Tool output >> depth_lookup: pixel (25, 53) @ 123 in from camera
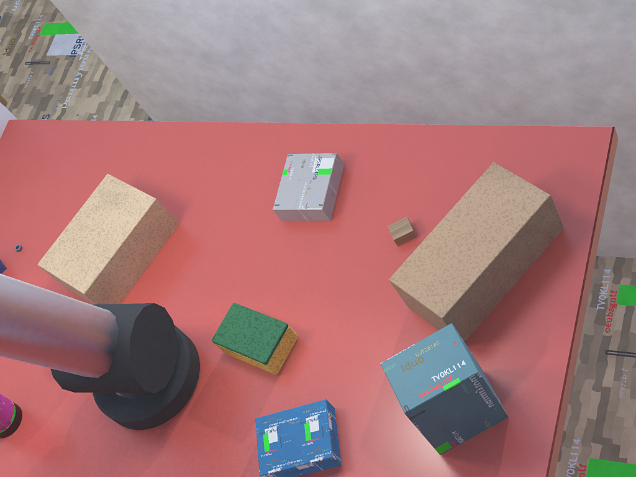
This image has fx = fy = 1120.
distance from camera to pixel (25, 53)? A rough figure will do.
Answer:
123 in.
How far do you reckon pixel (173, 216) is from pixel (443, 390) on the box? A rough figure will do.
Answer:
Roughly 22 in.
